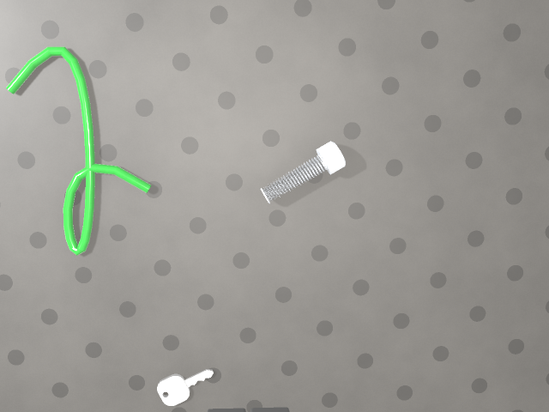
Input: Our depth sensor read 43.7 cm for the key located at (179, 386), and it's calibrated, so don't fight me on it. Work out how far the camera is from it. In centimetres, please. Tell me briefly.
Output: 43.7 cm, going by the figure you gave.
